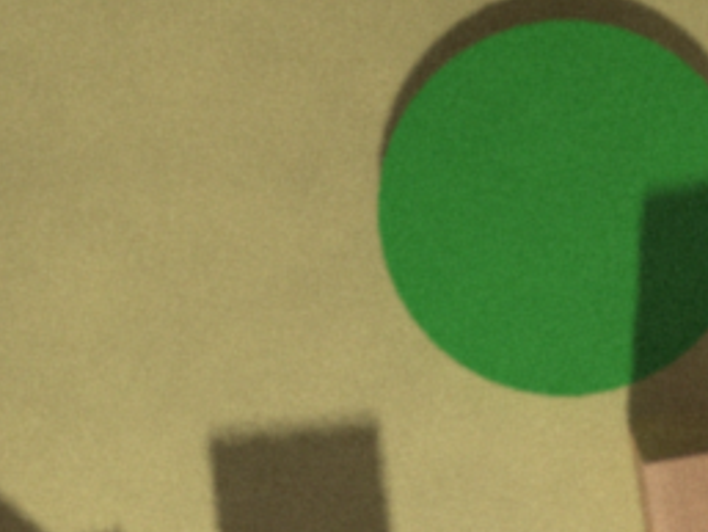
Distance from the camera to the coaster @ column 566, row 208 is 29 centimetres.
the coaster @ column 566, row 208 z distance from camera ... 29 centimetres
